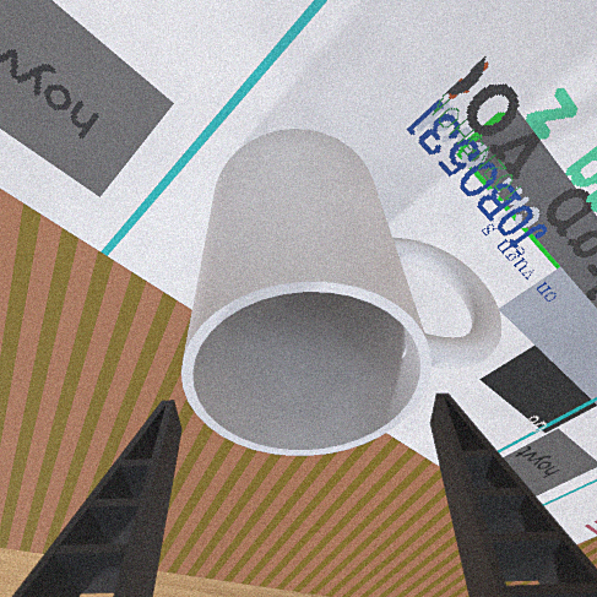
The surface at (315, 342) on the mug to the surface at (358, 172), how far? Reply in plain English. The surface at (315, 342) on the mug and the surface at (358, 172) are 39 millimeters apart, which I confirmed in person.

That's given as 39 millimeters.

